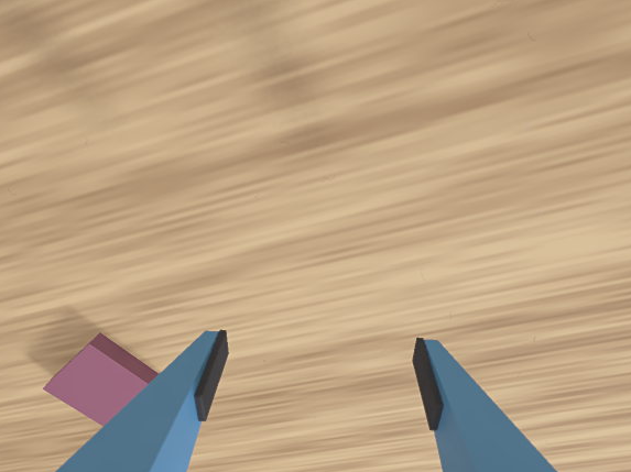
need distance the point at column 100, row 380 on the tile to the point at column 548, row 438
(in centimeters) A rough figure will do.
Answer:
Approx. 24 centimetres.
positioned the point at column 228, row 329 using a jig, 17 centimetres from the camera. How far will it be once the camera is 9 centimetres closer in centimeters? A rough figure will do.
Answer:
8 centimetres.
